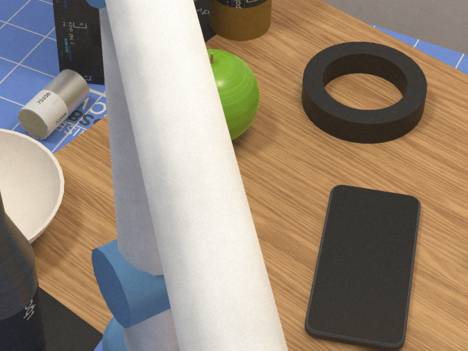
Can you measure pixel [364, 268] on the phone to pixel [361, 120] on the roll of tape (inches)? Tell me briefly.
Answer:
They're about 6 inches apart.
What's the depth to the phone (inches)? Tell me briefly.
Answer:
About 37 inches.
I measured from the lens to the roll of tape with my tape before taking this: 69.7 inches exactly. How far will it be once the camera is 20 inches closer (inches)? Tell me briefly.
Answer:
That comes to 49.7 inches.
